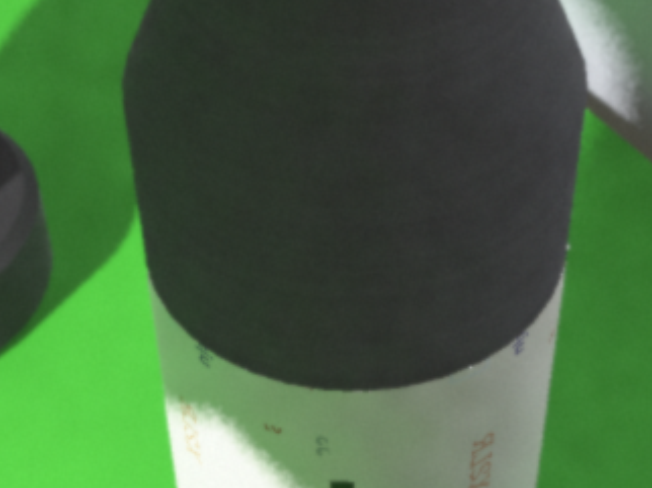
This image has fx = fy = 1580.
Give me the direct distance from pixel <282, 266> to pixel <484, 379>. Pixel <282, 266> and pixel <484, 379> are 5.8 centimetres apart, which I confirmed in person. 5.8 centimetres
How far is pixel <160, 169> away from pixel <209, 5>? 3.5 centimetres
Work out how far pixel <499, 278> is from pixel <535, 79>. 4 centimetres
